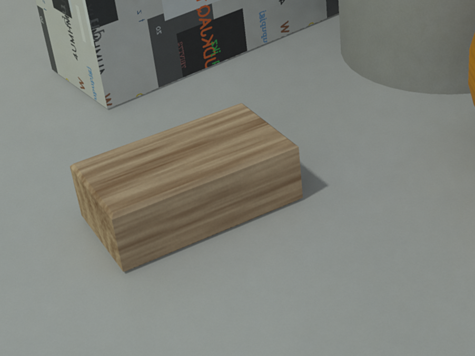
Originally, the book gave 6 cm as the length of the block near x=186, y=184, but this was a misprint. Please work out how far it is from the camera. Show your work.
Actual size ≈ 7.0 cm
Opposite edges: (86, 222), (296, 145)
Size in the image = √((296 - 86)² + (222 - 145)²) = 224 px
Focal length ≈ 900 px
Depth = focal length · actual size / size in the image = 900 · 7.0 / 224 = 28.1 cm
